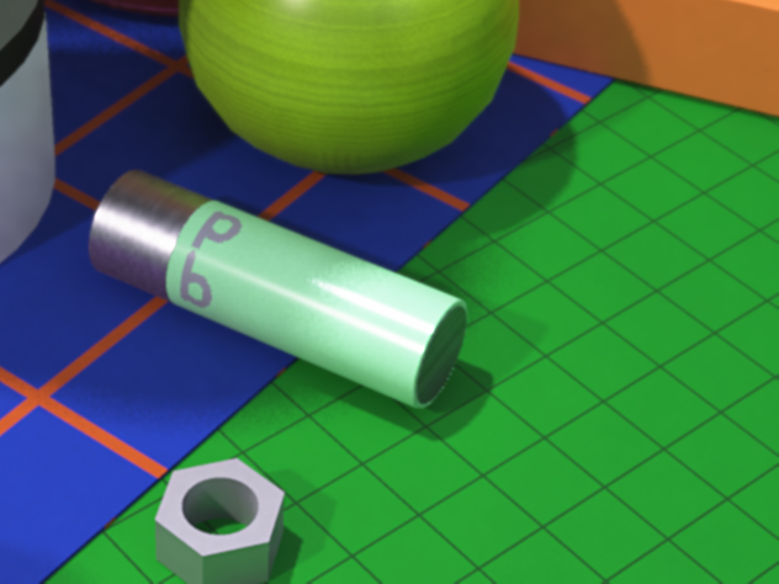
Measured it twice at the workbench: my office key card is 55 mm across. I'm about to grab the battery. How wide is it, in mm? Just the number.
21
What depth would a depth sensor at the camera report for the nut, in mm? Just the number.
345
